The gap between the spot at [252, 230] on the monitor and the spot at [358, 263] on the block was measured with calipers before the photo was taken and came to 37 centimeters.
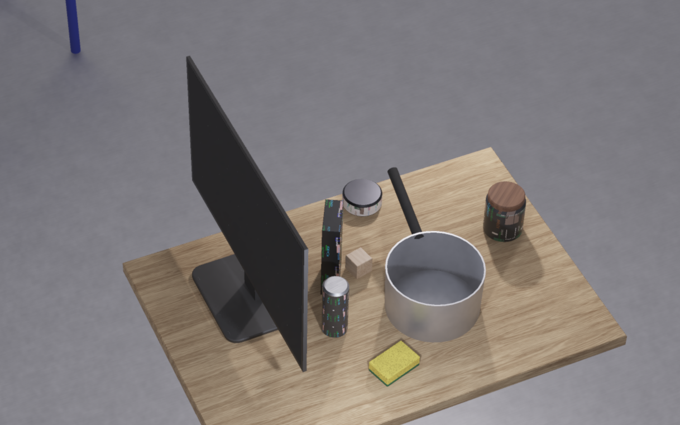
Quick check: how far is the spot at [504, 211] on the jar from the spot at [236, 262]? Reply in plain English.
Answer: The Euclidean distance from the spot at [504, 211] on the jar to the spot at [236, 262] measures 68 centimeters.
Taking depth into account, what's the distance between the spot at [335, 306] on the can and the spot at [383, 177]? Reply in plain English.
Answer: Taking depth into account, the spot at [335, 306] on the can and the spot at [383, 177] are 166 centimeters apart.
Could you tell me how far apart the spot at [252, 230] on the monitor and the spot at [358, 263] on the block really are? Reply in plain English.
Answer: Going straight from the spot at [252, 230] on the monitor to the spot at [358, 263] on the block covers 37 centimeters.
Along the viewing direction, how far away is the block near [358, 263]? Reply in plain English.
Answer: The range from the camera to the block near [358, 263] is 484 centimeters.
